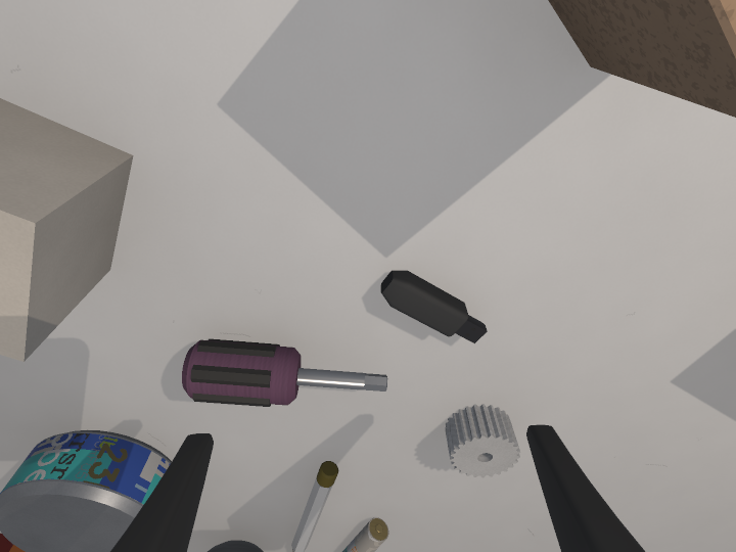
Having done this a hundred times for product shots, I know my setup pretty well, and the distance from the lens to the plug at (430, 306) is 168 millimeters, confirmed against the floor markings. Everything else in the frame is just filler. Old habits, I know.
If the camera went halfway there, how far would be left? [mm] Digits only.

84

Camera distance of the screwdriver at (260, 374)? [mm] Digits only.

174

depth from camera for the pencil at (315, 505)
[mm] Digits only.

250

